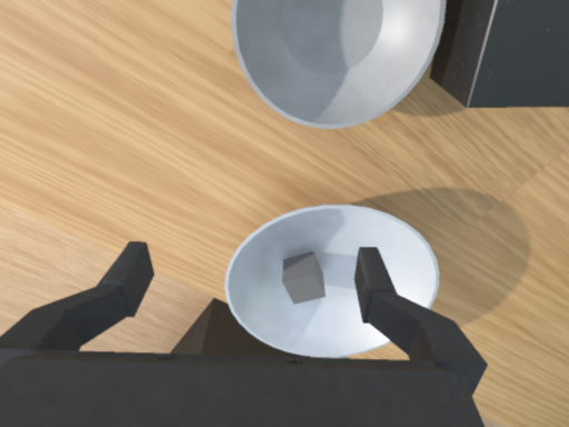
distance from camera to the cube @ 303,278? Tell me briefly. 12.9 inches, roughly.
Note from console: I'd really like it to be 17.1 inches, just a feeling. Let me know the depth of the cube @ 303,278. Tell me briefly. Approximately 12.9 inches.
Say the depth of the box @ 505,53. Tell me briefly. Close to 7.4 inches.
